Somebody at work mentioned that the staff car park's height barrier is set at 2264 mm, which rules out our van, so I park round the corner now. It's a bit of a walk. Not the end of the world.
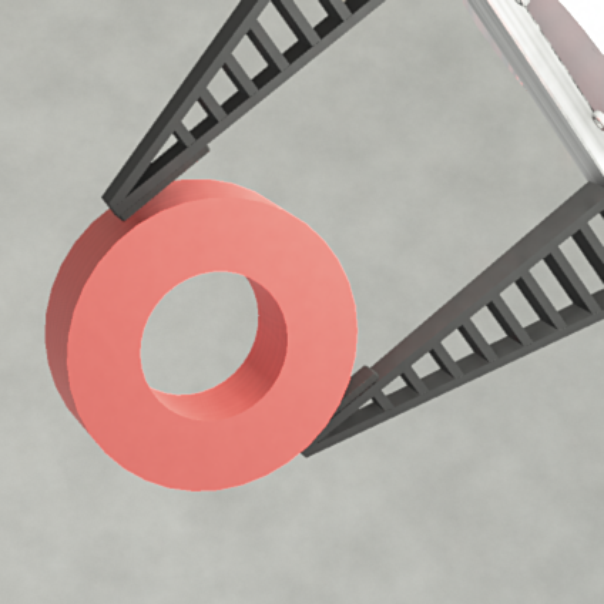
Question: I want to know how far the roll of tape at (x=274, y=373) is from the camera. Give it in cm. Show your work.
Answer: Physical size ≈ 6.5 cm
Edge pixels: (67, 254), (329, 417)
Apparent size = sqrt((329 - 67)^2 + (417 - 254)^2) = 309 px
Focal length ≈ 2300 px
Depth = focal length * physical size / apparent size = 2300 * 6.5 / 309 = 48.4 cm
